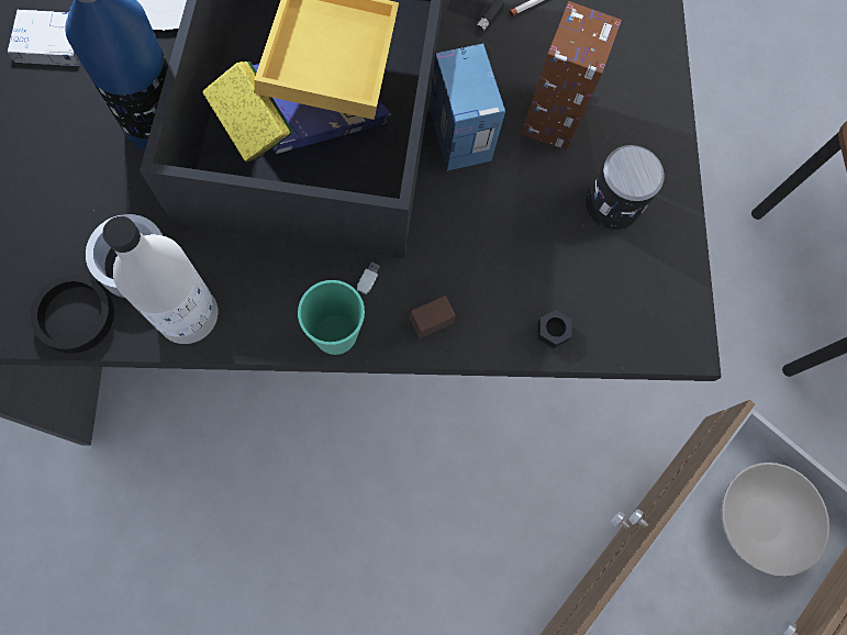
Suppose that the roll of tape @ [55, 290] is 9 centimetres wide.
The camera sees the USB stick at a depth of 102.3 centimetres.
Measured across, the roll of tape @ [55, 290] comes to 9 centimetres.
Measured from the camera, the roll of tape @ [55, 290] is 99.6 centimetres away.
